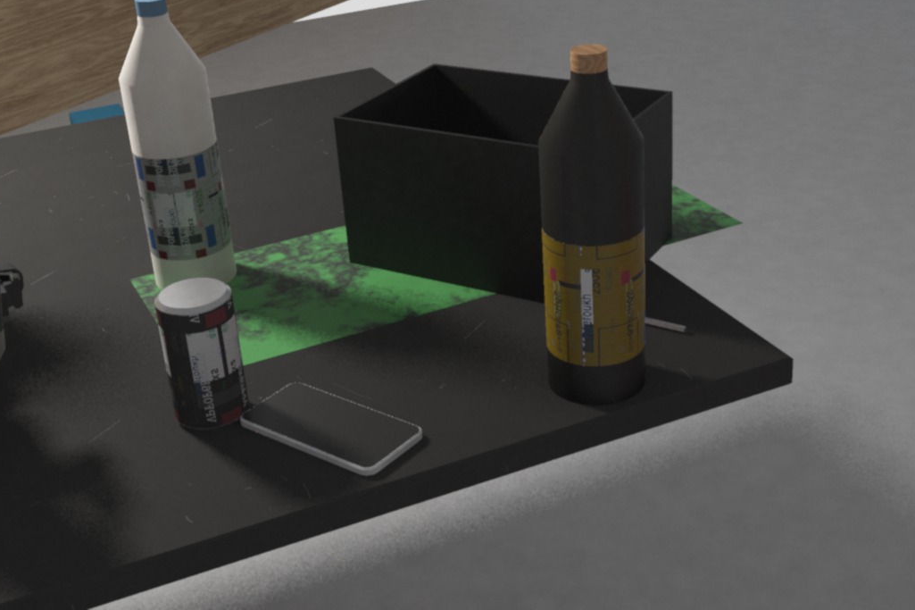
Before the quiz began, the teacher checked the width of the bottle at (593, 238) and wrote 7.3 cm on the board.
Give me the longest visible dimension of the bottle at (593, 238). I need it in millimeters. 271
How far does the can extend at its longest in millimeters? 115
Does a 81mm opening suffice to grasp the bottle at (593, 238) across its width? yes
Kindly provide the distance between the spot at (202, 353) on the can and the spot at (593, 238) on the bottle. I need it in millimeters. 296
